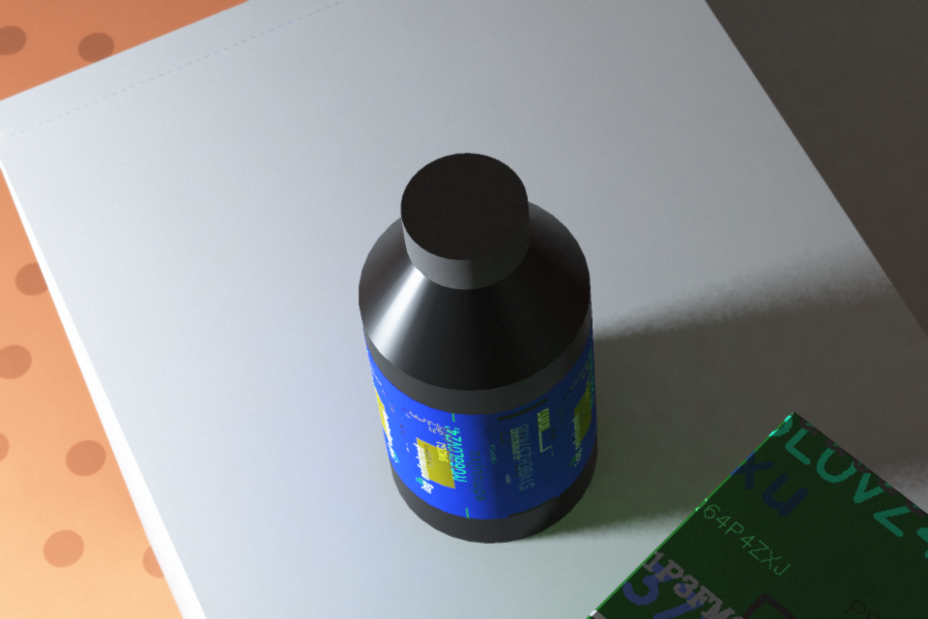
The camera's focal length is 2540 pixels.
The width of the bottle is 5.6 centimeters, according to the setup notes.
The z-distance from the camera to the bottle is 60.9 centimeters.
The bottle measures 5.6 centimeters across.
